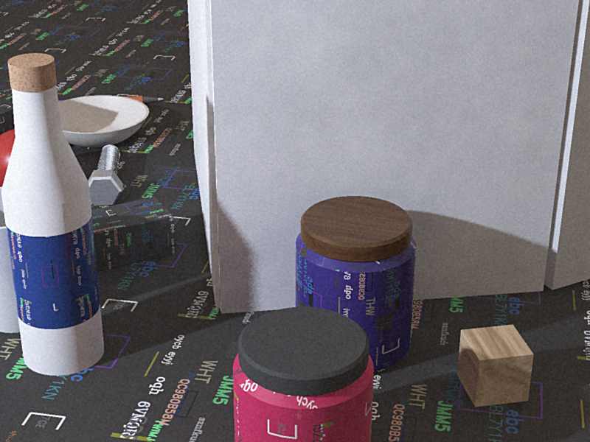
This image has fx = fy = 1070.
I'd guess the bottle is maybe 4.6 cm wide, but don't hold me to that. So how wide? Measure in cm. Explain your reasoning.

Depth ≈ 74.4 cm
Endpoints: (5, 218), (90, 209)
Size in the image = sqrt((90 - 5)^2 + (218 - 209)^2) = 85 px
Physical size = depth * size in the image / focal length = 74.4 * 85 / 1070 = 5.9 cm
